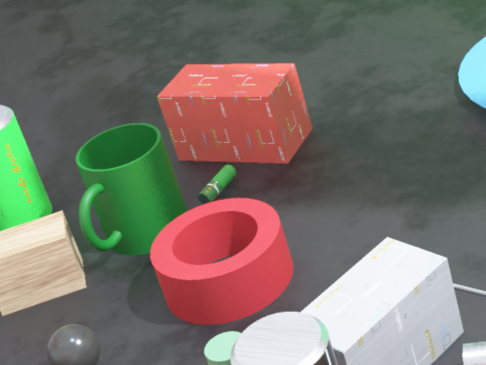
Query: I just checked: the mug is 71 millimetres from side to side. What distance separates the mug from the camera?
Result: 827 millimetres.
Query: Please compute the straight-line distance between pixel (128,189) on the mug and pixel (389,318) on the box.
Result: 247 millimetres.
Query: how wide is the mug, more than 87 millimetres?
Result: No.
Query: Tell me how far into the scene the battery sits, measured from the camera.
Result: 892 millimetres.
